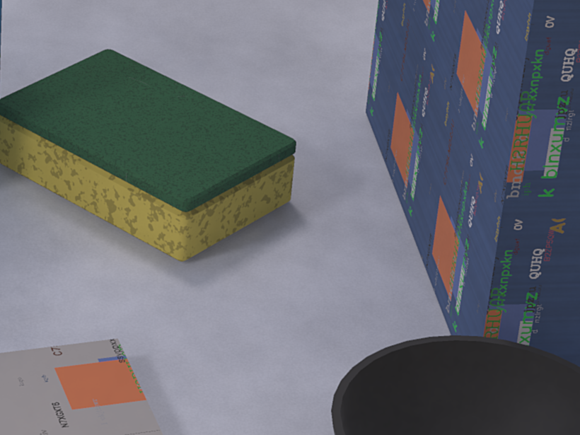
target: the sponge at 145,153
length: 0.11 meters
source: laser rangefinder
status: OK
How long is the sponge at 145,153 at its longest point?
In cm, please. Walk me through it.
Real size = 11.0 cm (as stated)
No estimate is needed, so the answer is 11.0 cm.
